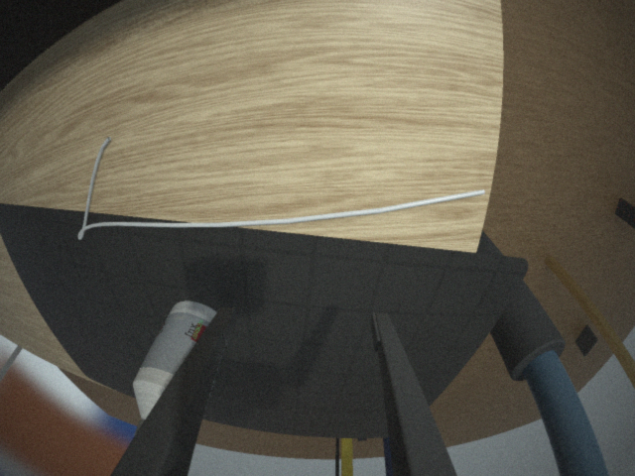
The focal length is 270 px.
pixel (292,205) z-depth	7 inches
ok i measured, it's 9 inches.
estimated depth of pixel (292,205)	9 inches
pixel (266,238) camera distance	10 inches
